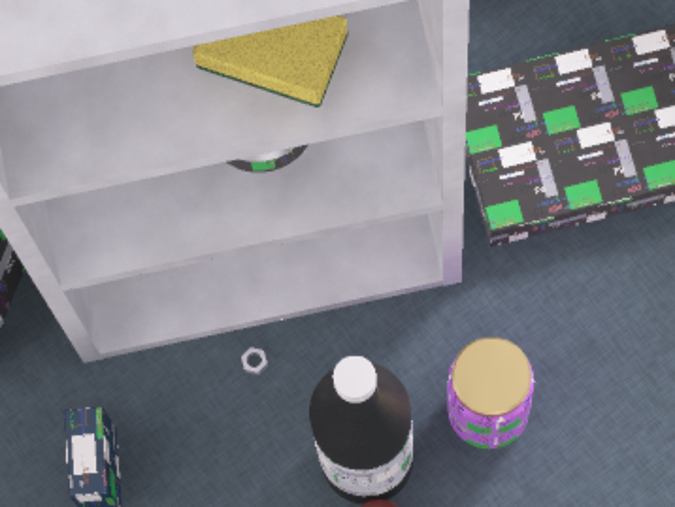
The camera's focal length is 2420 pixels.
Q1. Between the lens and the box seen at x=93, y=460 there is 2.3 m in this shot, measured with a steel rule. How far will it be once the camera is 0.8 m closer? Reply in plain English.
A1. It works out to 1.5 m.

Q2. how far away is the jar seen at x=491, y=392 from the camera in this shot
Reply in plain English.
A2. The jar seen at x=491, y=392 has a depth from the camera of 2.25 m.

